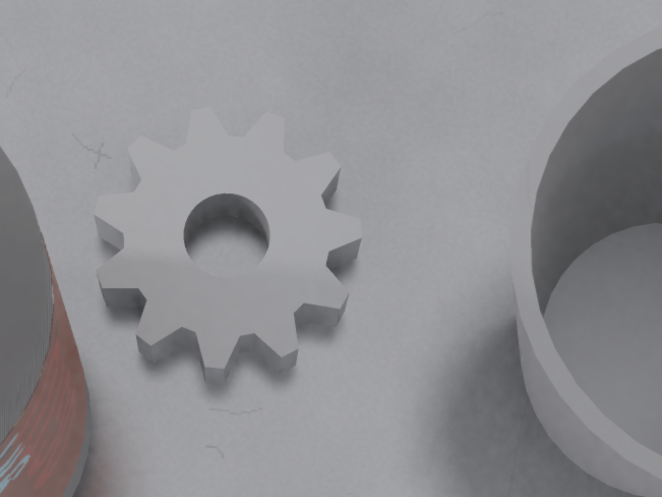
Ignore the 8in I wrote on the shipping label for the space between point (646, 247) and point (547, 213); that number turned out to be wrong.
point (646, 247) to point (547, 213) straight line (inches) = 2
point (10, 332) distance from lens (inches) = 12
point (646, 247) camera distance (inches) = 17
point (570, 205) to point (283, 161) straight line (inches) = 2
